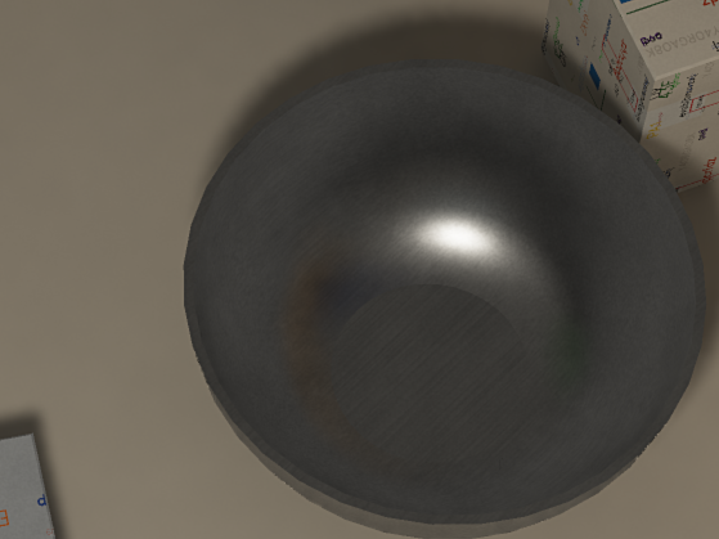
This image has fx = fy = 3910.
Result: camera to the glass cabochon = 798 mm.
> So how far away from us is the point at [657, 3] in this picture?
I'd say 1179 mm.
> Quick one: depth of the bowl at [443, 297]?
Somewhere near 1220 mm.
